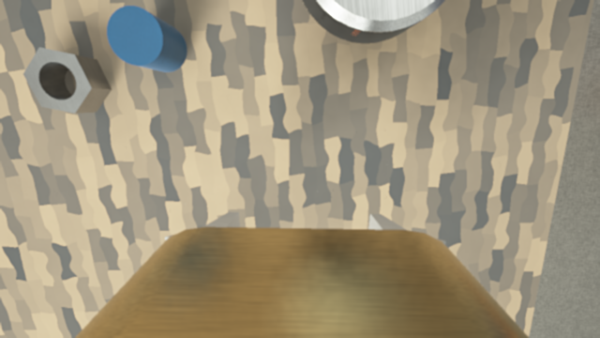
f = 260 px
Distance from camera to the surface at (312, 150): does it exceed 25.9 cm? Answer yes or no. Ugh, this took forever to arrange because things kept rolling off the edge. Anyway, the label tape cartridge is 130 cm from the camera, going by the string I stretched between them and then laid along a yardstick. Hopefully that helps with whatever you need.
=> No
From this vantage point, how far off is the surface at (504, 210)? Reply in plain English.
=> It's about 18.8 cm away.
